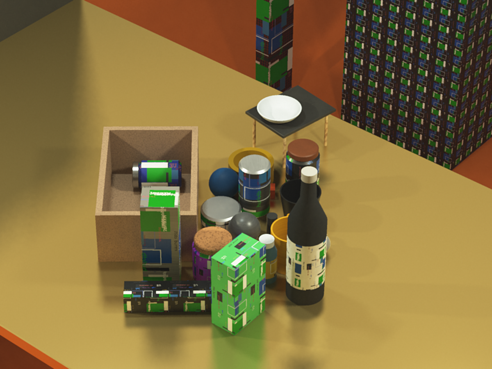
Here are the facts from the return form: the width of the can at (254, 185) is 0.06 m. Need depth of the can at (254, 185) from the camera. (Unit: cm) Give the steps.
Physical size ≈ 6.0 cm (from the question)
Edges: (238, 186), (269, 186)
Size in pixels = 269 - 238 = 31 px
Focal length ≈ 1620 px
Distance from the camera = focal length × physical size / size in pixels = 1620 × 6.0 / 31 = 313.5 cm
